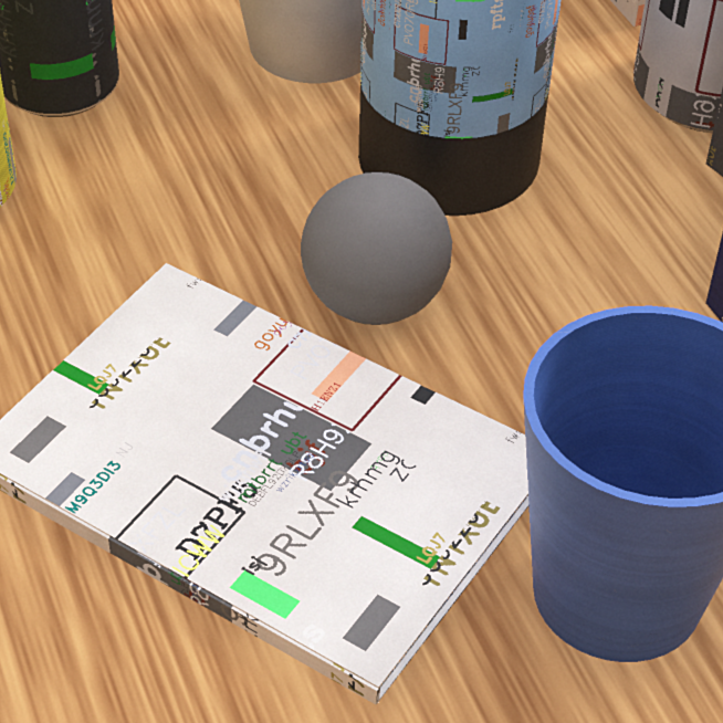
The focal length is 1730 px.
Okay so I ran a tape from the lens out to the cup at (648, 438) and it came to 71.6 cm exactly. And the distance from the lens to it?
71.6 cm.
